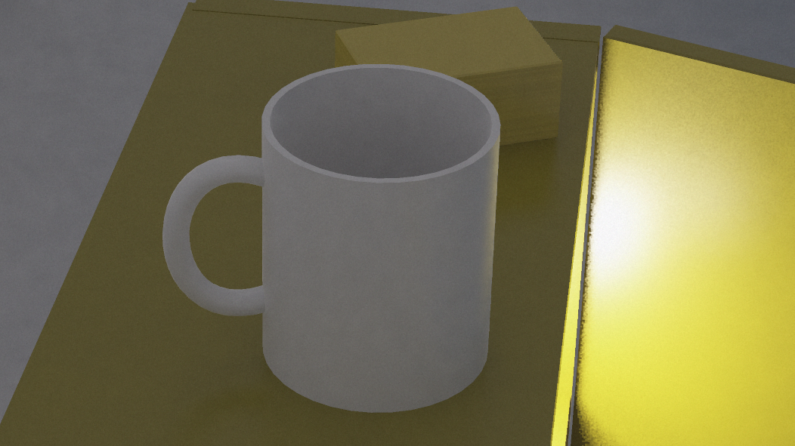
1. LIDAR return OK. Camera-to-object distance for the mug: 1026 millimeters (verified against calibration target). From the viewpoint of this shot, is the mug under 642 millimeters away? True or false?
false
